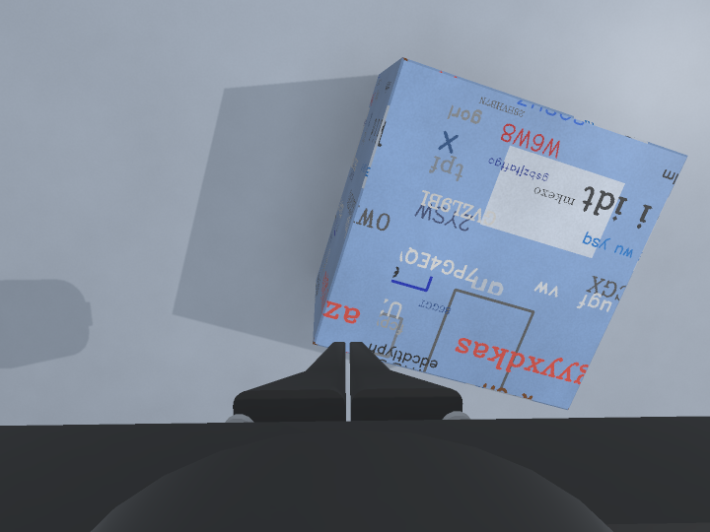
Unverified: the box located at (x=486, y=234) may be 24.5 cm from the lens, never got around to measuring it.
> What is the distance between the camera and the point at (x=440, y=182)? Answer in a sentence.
I'd estimate 18.4 cm.
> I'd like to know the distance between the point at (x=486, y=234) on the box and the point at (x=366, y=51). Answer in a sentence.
I'd say 11.4 cm.
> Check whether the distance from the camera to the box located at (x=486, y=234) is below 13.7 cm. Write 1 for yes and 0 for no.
0
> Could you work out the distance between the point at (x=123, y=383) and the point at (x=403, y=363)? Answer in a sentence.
It's about 17.2 cm.
